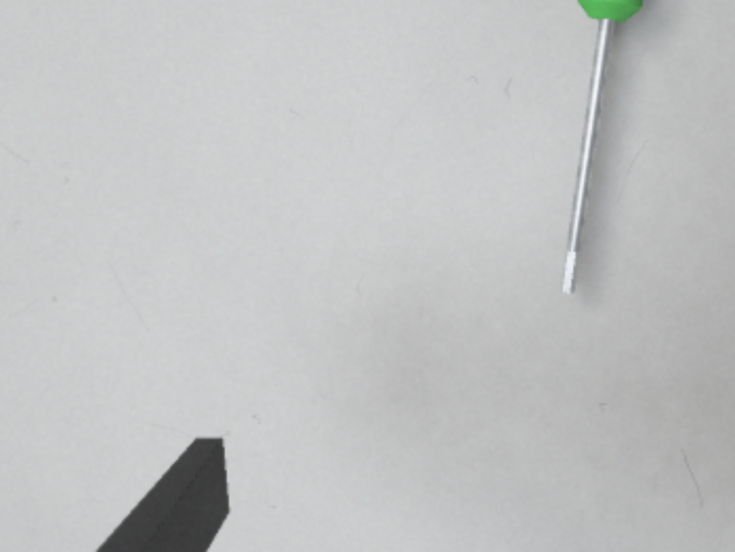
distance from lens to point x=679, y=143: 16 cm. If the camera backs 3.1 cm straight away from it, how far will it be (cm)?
19.1
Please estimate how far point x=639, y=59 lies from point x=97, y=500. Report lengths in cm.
18.9
